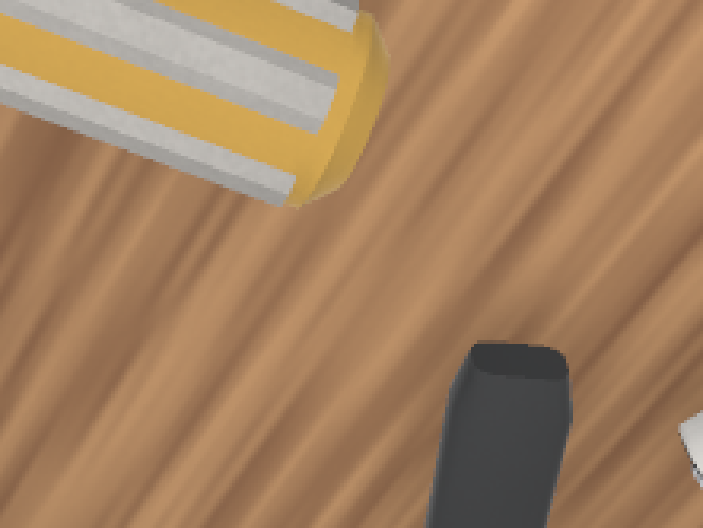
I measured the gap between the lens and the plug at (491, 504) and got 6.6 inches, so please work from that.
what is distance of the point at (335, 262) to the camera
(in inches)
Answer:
The depth is 6.3 inches.
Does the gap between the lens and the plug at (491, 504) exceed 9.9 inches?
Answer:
no
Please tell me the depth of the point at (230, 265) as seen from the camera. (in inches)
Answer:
It's 6.3 inches away.
